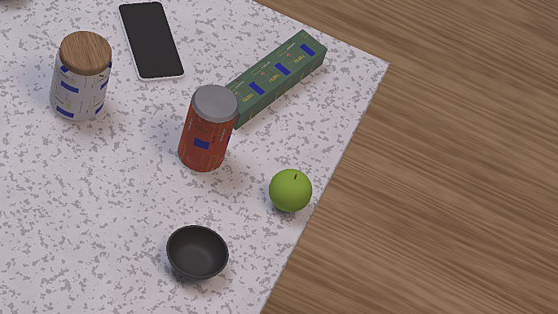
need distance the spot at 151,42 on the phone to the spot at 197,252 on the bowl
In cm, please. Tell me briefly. About 37 centimeters apart.
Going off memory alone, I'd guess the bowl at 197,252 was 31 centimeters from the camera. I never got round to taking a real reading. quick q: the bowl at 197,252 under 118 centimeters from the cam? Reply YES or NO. NO
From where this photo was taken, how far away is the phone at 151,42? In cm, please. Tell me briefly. I'd say 258 centimeters.
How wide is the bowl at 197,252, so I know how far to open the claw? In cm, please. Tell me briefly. Looks like 8 centimeters.
